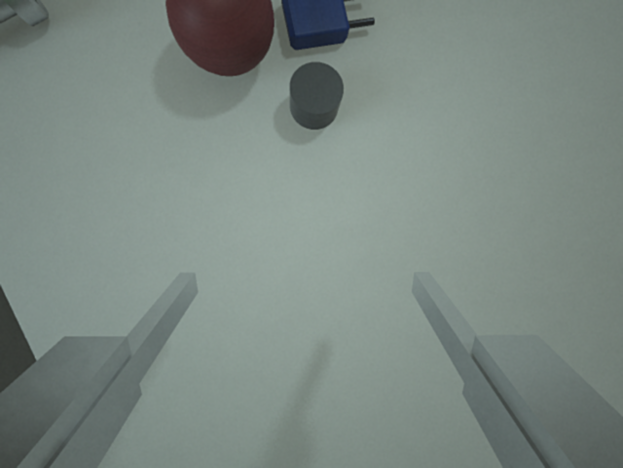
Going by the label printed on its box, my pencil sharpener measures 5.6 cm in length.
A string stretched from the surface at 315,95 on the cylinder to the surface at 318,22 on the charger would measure 5.1 cm.
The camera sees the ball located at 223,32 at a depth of 15.1 cm.
